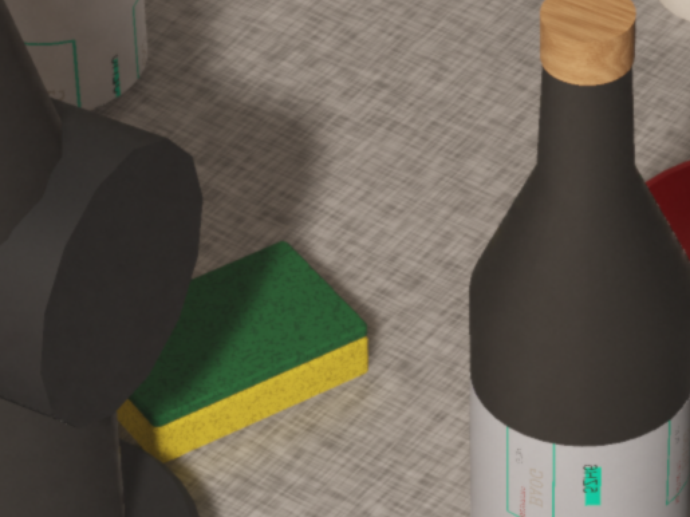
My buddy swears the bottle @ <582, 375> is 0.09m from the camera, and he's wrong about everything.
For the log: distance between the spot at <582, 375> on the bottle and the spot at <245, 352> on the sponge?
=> 0.27m
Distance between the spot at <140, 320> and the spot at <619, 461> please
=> 0.17m
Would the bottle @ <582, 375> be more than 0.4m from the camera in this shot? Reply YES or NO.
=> YES
